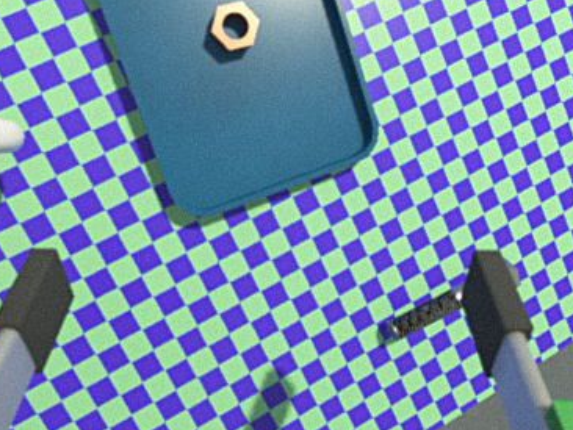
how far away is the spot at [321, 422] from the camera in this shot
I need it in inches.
9.4 inches
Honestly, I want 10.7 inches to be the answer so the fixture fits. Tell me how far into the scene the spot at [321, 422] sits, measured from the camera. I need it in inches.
9.4 inches
